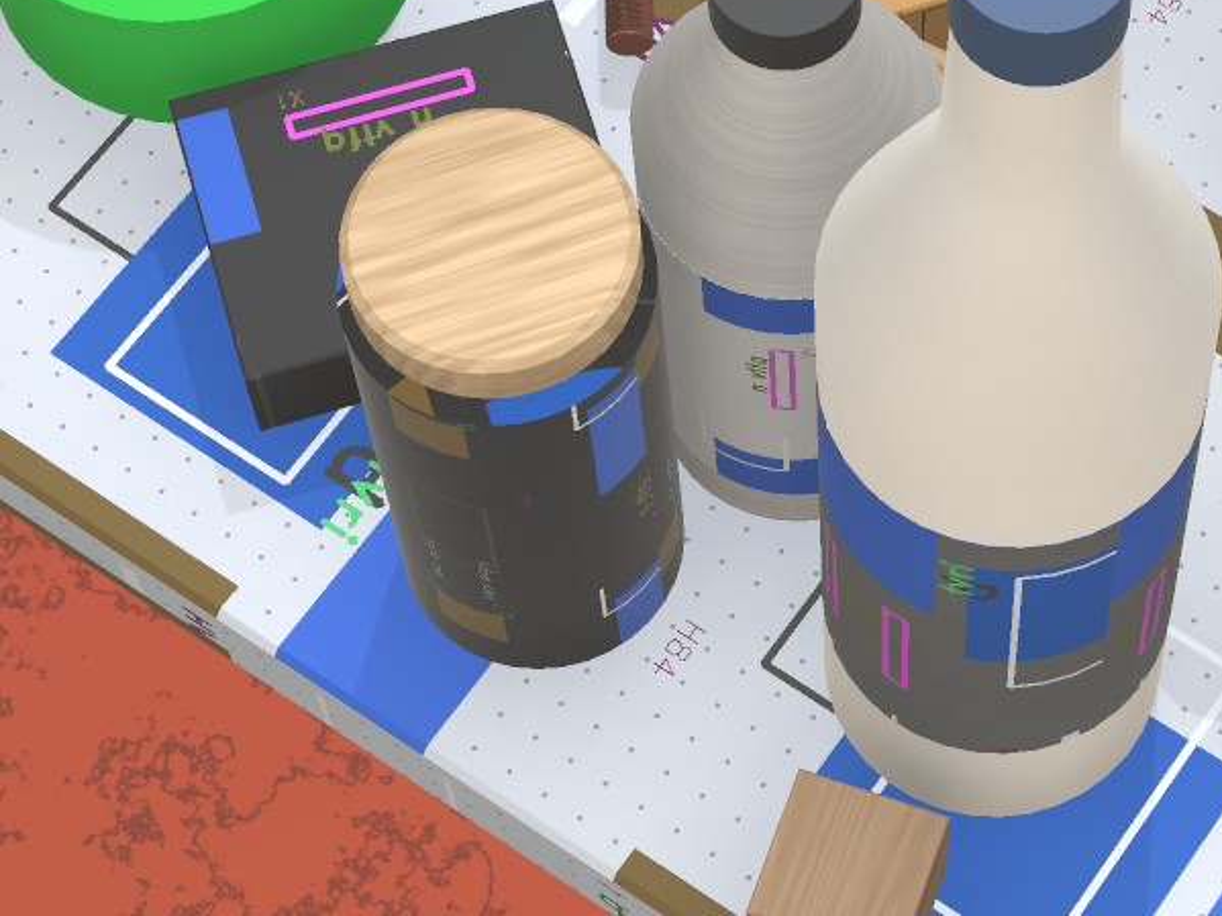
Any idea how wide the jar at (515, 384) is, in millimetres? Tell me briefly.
Maybe 63 millimetres.
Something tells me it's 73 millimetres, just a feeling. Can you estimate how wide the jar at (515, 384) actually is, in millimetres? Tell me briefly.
About 63 millimetres.
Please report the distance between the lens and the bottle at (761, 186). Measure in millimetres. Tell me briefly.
It's 799 millimetres away.
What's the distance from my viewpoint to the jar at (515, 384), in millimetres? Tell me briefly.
The depth is 777 millimetres.
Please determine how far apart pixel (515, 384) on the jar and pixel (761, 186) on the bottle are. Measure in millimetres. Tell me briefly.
About 64 millimetres, straight-line.
